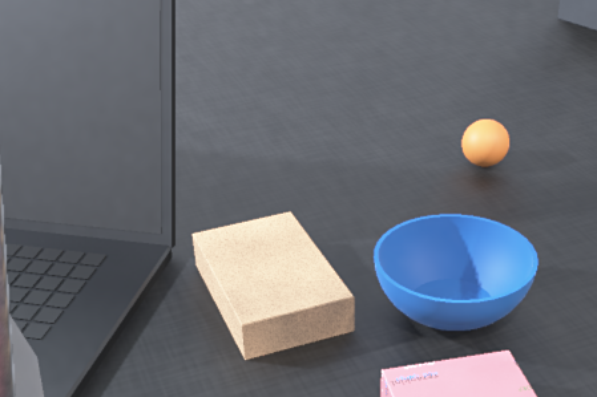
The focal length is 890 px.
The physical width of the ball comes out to 0.04m.
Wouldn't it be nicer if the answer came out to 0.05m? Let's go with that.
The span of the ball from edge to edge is 0.04m.
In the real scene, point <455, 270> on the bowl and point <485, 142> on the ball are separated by 0.18m, point to point.
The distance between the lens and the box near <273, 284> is 0.64m.
